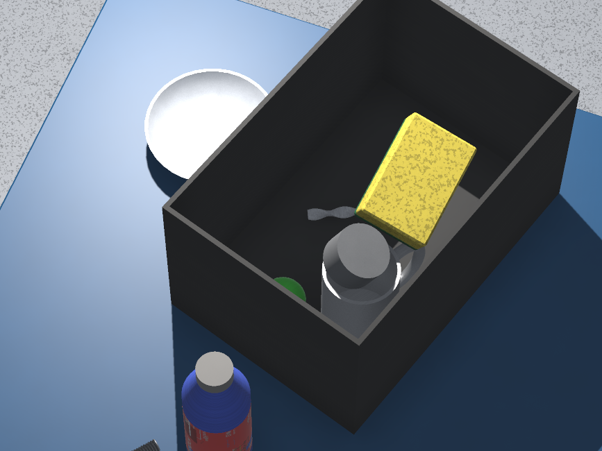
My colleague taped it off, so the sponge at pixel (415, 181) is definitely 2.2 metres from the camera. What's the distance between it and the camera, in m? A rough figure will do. 2.2 metres
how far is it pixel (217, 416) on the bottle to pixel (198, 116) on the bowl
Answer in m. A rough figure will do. Approximately 0.4 metres
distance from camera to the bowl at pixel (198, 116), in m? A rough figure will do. Approximately 2.4 metres
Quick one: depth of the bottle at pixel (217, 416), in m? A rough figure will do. Approximately 2.1 metres
